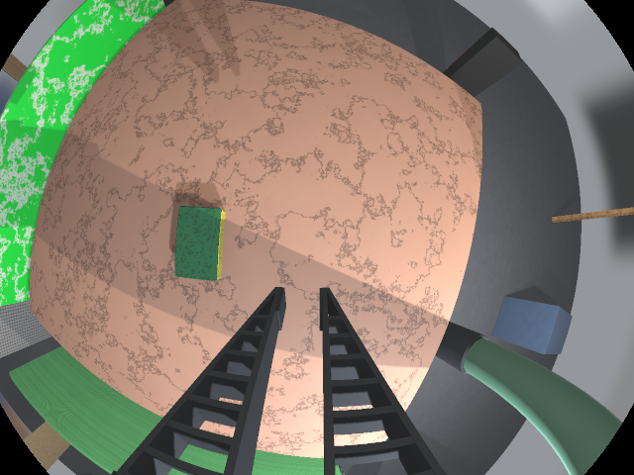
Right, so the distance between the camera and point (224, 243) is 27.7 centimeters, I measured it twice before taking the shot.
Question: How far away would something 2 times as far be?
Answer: 55.4 centimeters

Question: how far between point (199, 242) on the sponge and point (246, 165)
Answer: About 12.2 centimeters

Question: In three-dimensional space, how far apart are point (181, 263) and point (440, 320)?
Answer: About 41 centimeters

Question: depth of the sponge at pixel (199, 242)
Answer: About 24.5 centimeters

